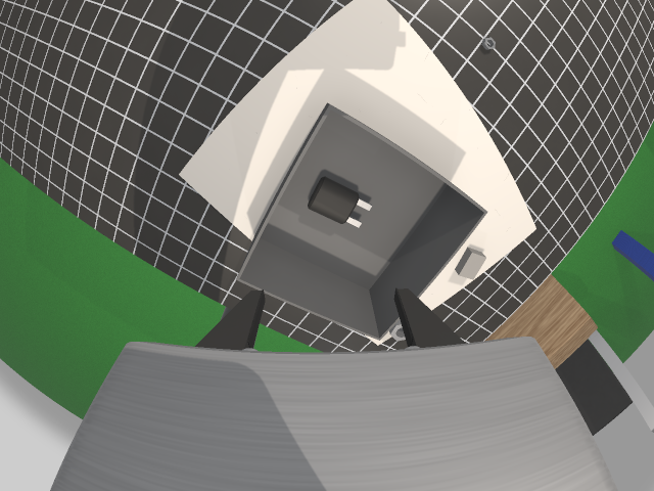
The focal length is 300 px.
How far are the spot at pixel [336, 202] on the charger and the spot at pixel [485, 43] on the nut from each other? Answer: Approximately 23.8 cm
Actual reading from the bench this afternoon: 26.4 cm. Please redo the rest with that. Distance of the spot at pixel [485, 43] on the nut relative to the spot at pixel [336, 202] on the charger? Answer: 26.4 cm
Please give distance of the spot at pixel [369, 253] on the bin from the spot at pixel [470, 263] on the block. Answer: Approximately 14.6 cm
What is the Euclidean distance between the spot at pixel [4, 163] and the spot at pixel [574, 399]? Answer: Approximately 469.4 cm
